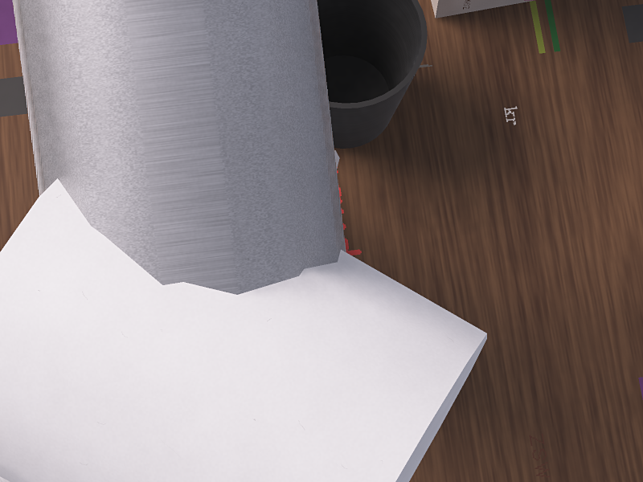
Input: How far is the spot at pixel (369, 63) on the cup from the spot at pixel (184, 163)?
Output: approx. 57.6 cm
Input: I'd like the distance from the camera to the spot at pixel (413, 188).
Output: approx. 89.3 cm
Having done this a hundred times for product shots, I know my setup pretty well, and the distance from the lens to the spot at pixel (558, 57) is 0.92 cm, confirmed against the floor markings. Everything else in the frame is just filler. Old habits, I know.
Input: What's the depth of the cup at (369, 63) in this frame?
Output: approx. 91.3 cm
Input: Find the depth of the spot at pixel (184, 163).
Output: approx. 34.7 cm
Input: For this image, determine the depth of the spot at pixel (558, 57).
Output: Roughly 91.9 cm. The 0.92 cm figure must have the wrong number or unit.
